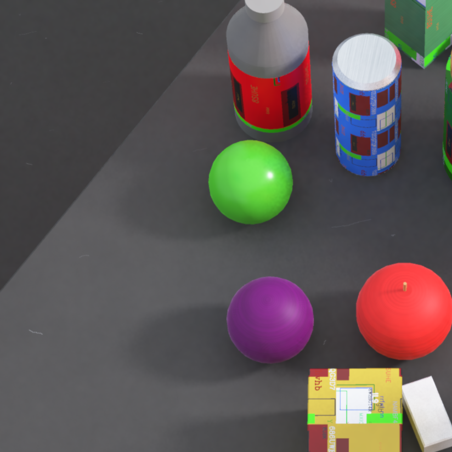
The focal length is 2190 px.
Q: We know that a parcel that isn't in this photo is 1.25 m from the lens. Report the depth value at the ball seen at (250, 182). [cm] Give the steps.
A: Real size ≈ 6.6 cm
Edge pixels: (215, 205), (285, 159)
Size in pixels = √((285 - 215)² + (205 - 159)²) = 84 px
Distance = focal length × real size / size in pixels = 2190 × 6.6 / 84 = 172.1 cm
